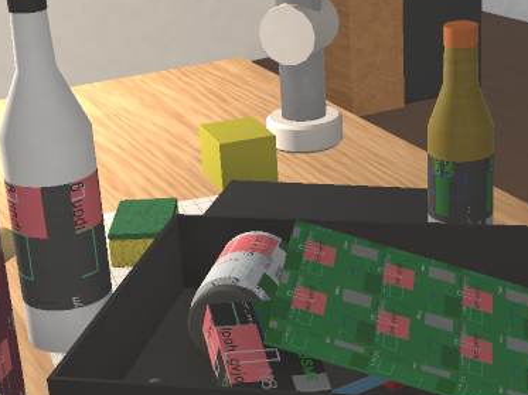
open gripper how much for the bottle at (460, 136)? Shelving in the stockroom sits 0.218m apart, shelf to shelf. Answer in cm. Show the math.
Distance ~ 110.5 cm
Edges: (429, 122), (491, 122)
Apparent span = 491 - 429 = 62 px
Focal length ~ 1250 px
True span = distance * apparent span / focal length = 110.5 * 62 / 1250 = 5.5 cm
